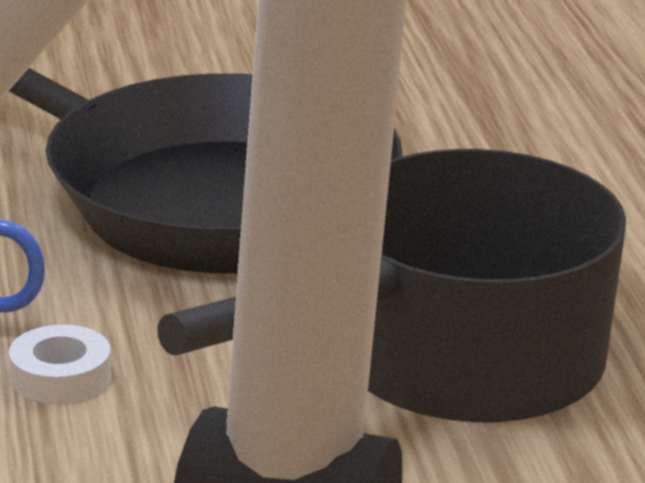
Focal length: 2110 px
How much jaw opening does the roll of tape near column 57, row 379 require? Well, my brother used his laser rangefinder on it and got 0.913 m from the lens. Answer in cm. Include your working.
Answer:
Distance = 91.3 cm (your figure)
Endpoints: (10, 364), (109, 364)
Apparent size = 109 − 10 = 99 px
Real size = distance × apparent size ÷ focal length = 91.3 × 99 ÷ 2110 = 4.3 cm
